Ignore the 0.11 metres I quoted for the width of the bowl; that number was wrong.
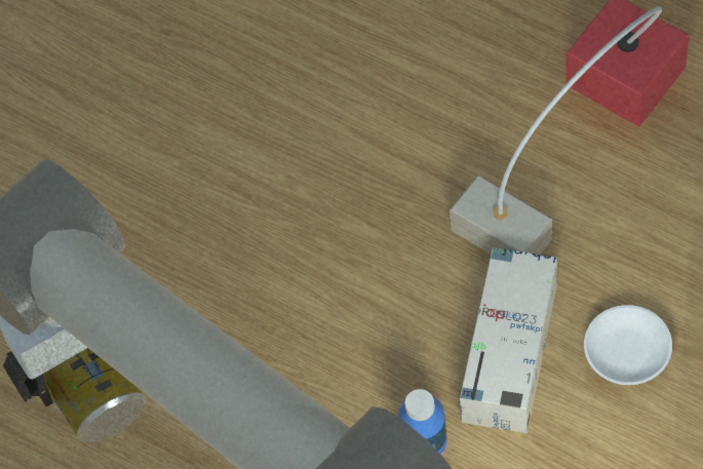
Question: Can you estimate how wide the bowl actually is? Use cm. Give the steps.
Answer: Depth ≈ 228.7 cm
Opposite edges: (584, 344), (671, 344)
Size in pixels = 671 - 584 = 87 px
Focal length ≈ 2090 px
True size = depth × size in pixels / focal length = 228.7 × 87 / 2090 = 9.5 cm
